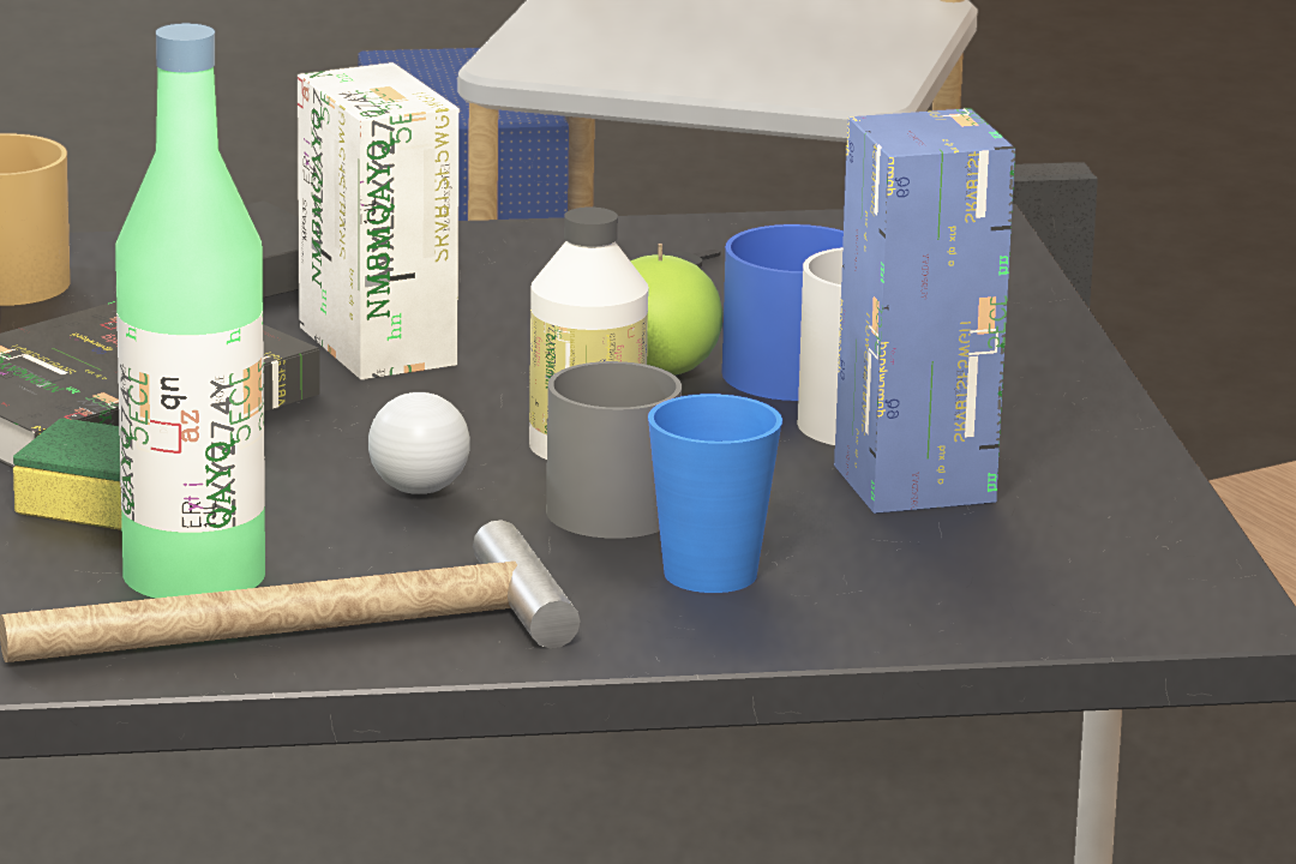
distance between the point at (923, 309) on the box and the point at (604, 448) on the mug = 0.2 m
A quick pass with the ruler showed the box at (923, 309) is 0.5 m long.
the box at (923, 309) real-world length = 0.5 m
